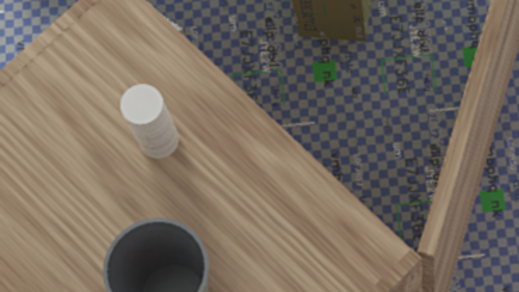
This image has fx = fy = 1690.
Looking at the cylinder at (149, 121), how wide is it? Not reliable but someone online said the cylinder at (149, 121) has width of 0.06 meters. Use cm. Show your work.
Distance from the camera: about 128.7 cm
Opposite edges: (132, 130), (167, 112)
Apparent size = sqrt((167 - 132)^2 + (130 - 112)^2) = 39 px
True size = distance from the camera * apparent size / focal length = 128.7 * 39 / 1690 = 3.0 cm
